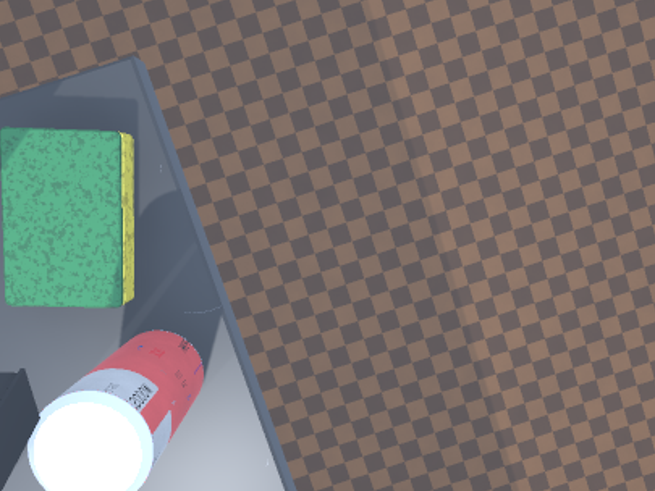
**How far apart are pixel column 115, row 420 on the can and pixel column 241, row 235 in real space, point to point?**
81.3 cm

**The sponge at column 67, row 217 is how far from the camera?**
40.7 cm

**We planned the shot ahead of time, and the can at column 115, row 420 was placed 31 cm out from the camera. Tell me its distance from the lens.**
31 cm

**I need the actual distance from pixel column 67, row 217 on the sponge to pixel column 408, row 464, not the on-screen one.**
86.9 cm

